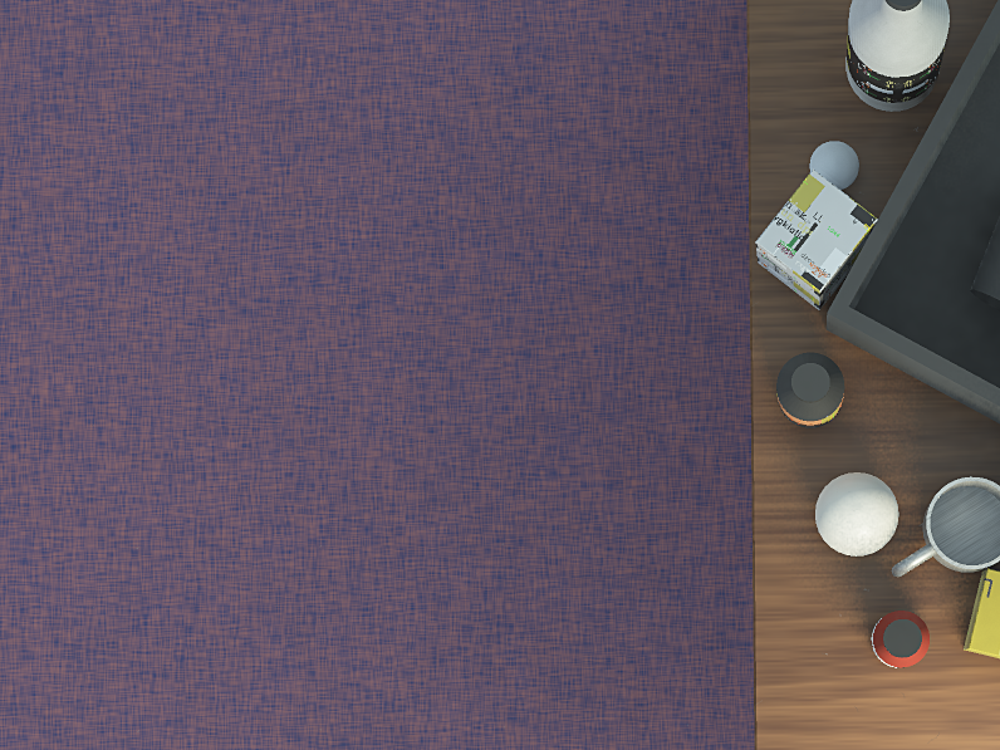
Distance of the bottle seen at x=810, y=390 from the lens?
Approximately 2.48 meters.
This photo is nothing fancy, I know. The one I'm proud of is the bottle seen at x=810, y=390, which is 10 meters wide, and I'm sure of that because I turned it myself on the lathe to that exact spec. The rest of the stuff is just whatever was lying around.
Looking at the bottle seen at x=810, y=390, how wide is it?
Roughly 0.05 meters. The 10 meters figure must have the wrong number or unit.
